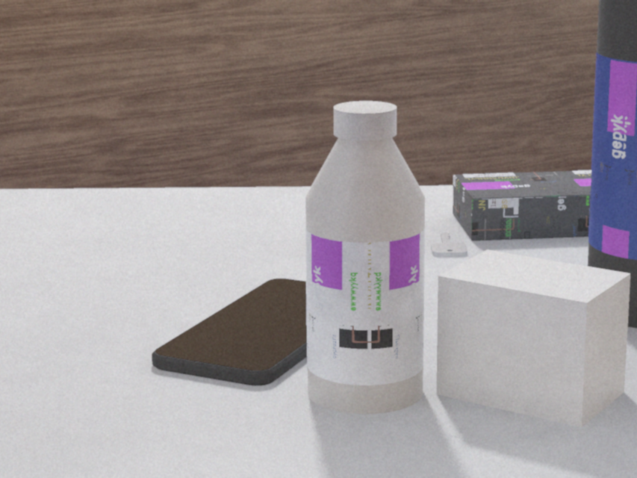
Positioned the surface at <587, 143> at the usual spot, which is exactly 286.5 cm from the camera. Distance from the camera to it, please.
286.5 cm
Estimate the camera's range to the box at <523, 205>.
75.5 cm
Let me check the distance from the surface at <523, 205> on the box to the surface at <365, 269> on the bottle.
24.6 cm
